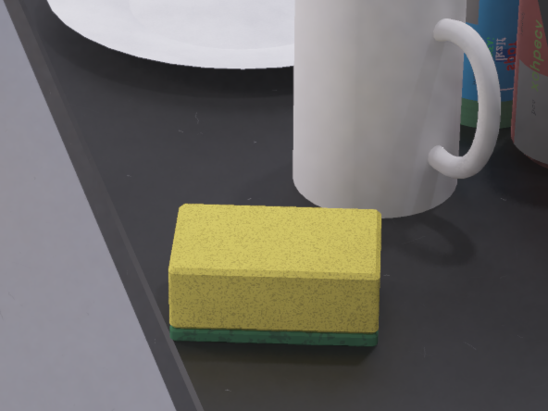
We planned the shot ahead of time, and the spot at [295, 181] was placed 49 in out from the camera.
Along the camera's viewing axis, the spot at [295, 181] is 49 in out.
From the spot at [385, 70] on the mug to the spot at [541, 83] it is 4.2 in.
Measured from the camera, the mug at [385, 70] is 46.2 in away.
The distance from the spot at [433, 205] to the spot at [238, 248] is 6.2 in.
